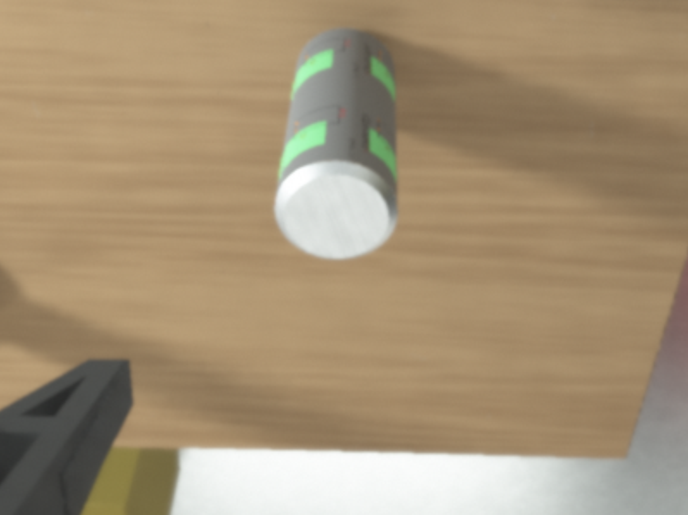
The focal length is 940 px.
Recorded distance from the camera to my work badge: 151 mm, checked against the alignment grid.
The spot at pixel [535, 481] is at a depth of 2191 mm.
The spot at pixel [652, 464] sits 2140 mm from the camera.
